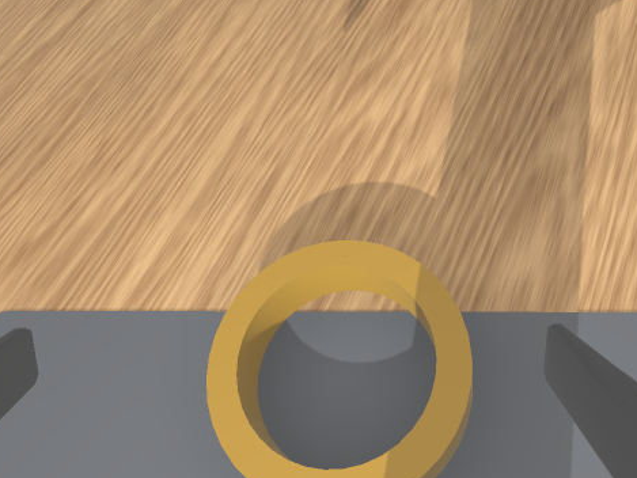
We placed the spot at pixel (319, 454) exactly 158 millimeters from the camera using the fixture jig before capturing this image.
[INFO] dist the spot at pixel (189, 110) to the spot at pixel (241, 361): 132 millimeters
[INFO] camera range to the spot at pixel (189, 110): 246 millimeters
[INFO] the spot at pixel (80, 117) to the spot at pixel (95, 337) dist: 120 millimeters
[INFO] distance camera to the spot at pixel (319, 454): 158 millimeters
